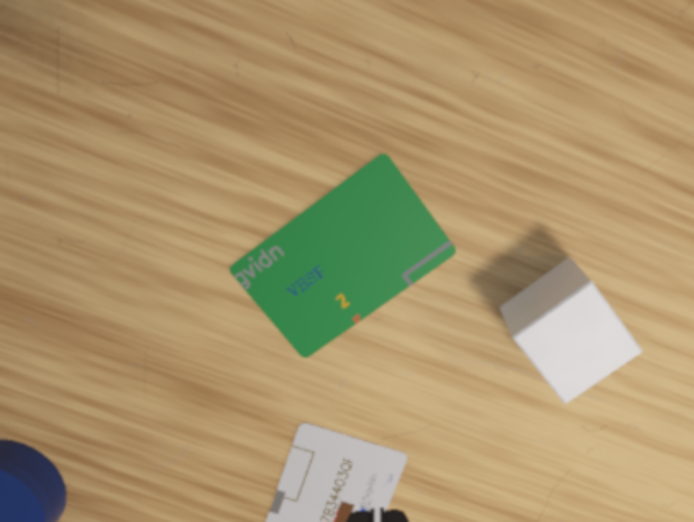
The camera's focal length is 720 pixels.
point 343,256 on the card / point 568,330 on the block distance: 101 mm
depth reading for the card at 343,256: 314 mm
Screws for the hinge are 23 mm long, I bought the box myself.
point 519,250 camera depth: 309 mm
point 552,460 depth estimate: 335 mm
